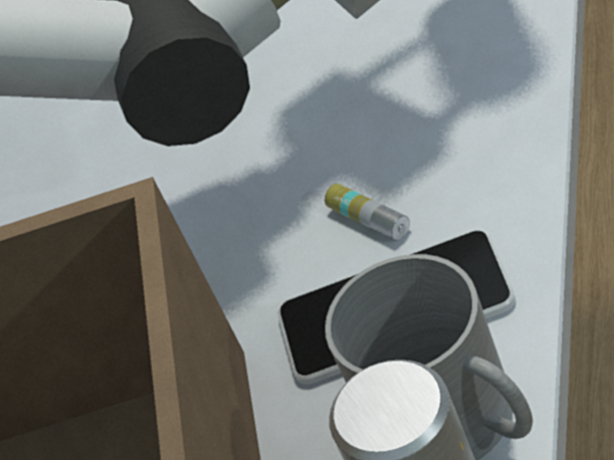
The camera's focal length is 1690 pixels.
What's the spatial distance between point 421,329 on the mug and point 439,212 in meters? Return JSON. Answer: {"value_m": 0.131}
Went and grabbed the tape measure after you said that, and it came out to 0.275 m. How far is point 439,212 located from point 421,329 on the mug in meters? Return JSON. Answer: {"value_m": 0.275}
